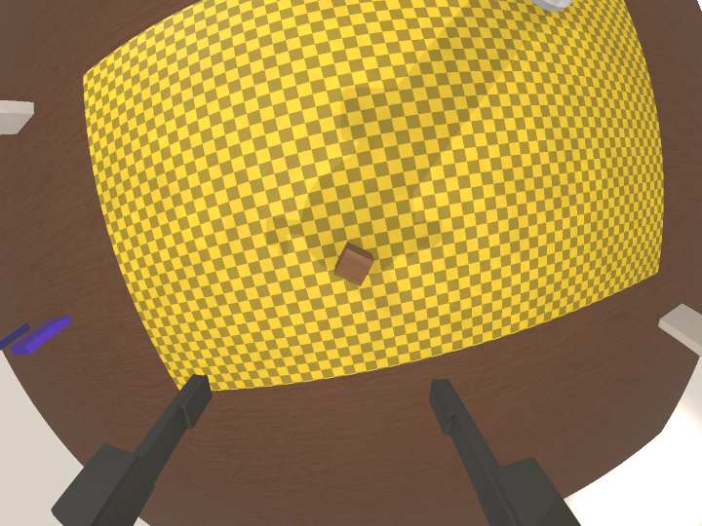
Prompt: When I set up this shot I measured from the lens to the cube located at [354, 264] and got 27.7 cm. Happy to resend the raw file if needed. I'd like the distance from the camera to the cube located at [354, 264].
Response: 27.7 cm

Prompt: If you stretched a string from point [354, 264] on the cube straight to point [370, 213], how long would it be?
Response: 5.6 cm

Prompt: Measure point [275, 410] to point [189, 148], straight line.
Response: 164.5 cm

